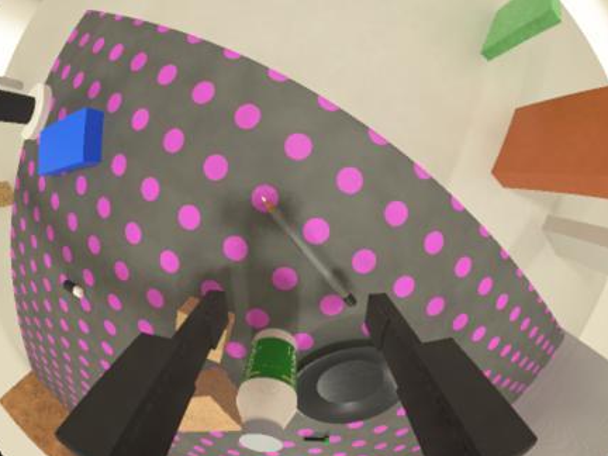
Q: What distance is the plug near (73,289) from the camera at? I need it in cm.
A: 21 cm.
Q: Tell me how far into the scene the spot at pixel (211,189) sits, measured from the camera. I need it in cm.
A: 20 cm.
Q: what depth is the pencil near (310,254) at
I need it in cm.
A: 20.2 cm.
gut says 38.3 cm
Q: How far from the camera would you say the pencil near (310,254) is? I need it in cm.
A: 20.2 cm.
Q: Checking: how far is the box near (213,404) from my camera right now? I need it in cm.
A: 19.2 cm.
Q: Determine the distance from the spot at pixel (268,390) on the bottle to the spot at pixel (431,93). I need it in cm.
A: 140 cm.
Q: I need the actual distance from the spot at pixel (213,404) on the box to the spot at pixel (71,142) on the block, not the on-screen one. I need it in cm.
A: 32.2 cm.
